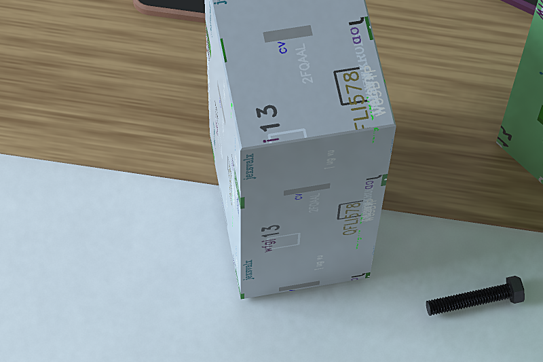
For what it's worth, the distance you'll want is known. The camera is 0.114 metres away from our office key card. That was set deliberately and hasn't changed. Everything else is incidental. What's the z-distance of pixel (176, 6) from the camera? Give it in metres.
0.904
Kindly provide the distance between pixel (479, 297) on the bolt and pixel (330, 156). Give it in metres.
0.159
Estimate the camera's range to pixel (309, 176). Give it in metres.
0.726
